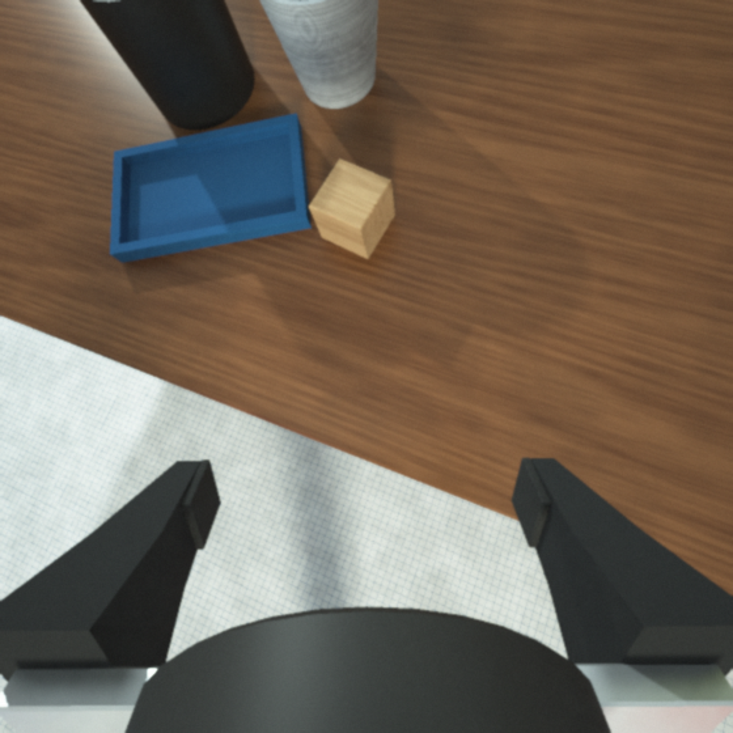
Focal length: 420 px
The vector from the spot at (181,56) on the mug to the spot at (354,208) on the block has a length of 16.4 centimetres.
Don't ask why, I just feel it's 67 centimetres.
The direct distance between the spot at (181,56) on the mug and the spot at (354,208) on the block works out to 16.4 centimetres.
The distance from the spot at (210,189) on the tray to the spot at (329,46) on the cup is 13 centimetres.
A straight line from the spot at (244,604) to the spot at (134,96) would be 92.7 centimetres long.
